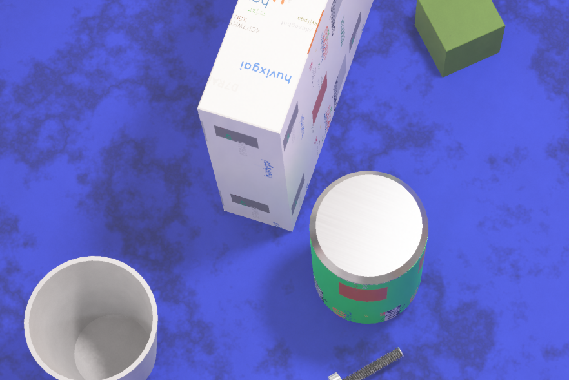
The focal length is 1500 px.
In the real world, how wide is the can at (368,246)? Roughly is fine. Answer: ~7 centimetres
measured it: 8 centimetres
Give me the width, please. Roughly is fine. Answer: 8 centimetres
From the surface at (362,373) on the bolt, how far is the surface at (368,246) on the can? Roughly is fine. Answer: ~13 centimetres
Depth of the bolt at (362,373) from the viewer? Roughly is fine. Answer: ~113 centimetres
